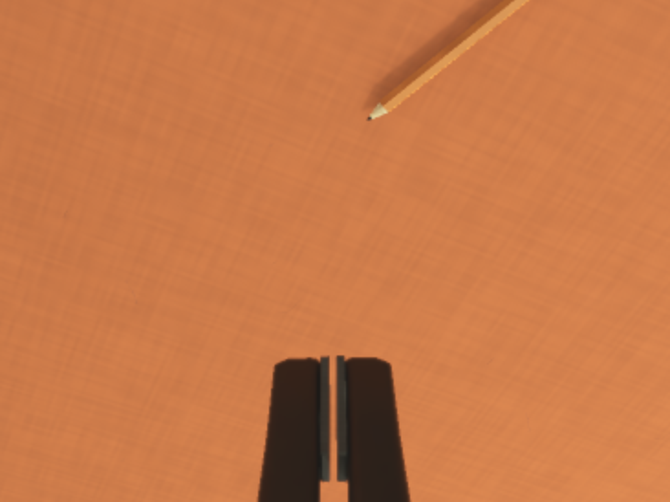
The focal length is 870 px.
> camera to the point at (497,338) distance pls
The range from the camera to the point at (497,338) is 489mm.
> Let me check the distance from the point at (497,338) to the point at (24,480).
Taking depth into account, the point at (497,338) and the point at (24,480) are 311mm apart.
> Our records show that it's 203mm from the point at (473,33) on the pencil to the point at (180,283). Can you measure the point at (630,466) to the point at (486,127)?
Measured in 3D, the distance from the point at (630,466) to the point at (486,127) is 266mm.
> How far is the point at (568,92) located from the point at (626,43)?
The direct distance between the point at (568,92) and the point at (626,43) works out to 33mm.
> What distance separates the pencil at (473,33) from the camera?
The range from the camera to the pencil at (473,33) is 374mm.
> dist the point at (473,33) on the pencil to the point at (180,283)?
In the real scene, the point at (473,33) on the pencil and the point at (180,283) are separated by 203mm, point to point.
